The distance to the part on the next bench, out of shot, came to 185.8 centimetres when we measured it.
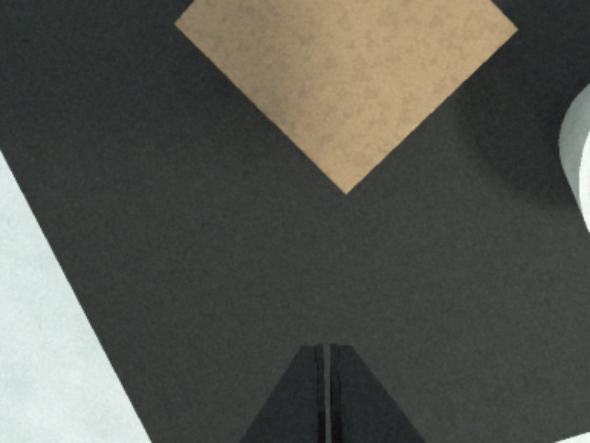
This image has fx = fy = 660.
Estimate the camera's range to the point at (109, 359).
33.5 centimetres.
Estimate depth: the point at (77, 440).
35.3 centimetres.
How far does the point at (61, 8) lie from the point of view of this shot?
29.3 centimetres.
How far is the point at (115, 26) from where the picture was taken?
29.2 centimetres.
